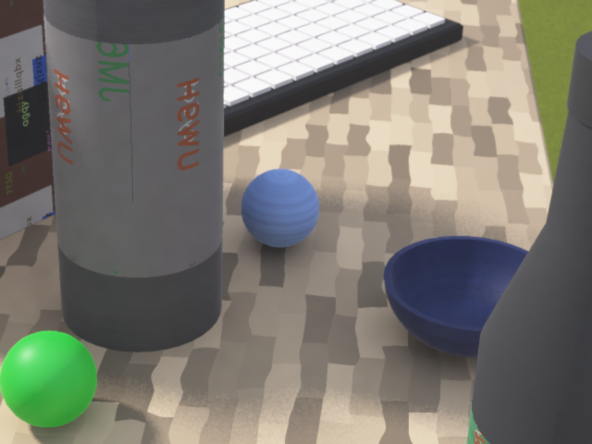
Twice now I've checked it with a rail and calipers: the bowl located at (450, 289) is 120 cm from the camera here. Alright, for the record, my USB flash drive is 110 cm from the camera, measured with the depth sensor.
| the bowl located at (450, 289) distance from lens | 120 cm |
